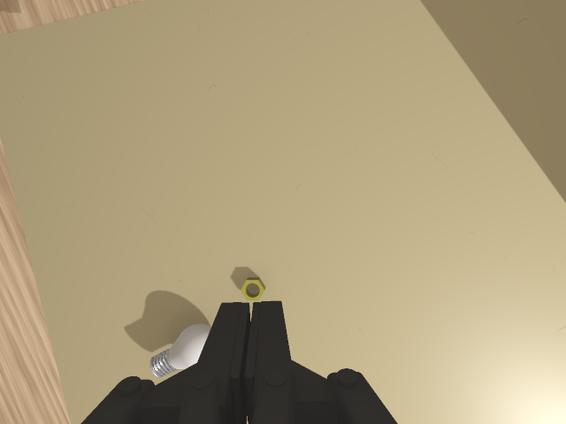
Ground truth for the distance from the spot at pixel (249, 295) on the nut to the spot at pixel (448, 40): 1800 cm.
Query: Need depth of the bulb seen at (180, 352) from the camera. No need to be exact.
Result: 23 cm
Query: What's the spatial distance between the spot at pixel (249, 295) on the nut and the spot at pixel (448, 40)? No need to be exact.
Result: It looks closer to 19 cm, so I'd double-check that 1800 cm.
